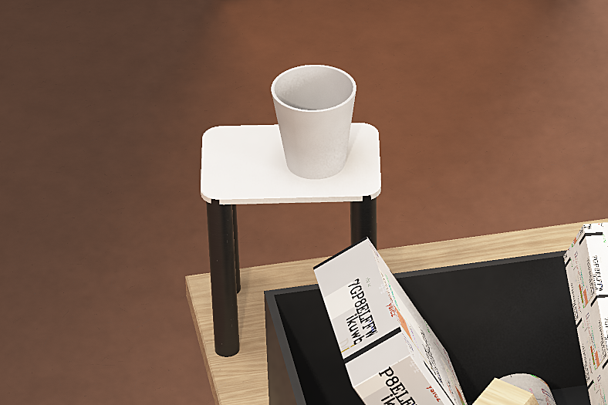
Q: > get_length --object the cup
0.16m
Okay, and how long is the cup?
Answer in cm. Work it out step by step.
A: Physical size = 16.0 cm (from the question)
There's nothing to calculate: the length is 16.0 cm.
